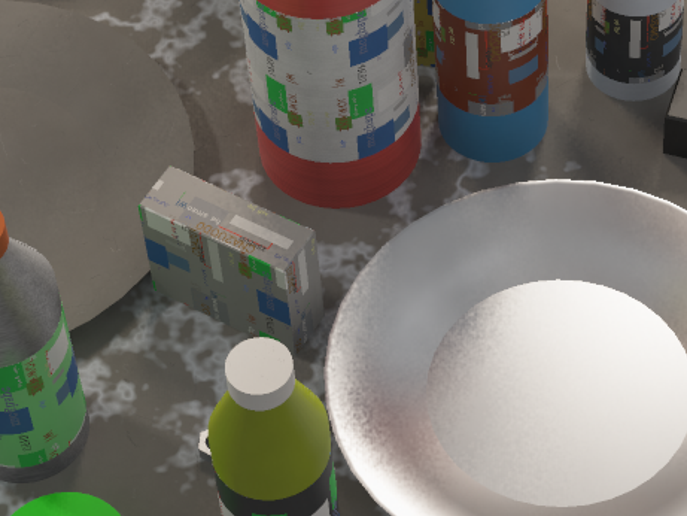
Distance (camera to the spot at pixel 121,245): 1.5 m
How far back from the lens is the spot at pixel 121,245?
1.5 m
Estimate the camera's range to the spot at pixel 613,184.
1.52 m
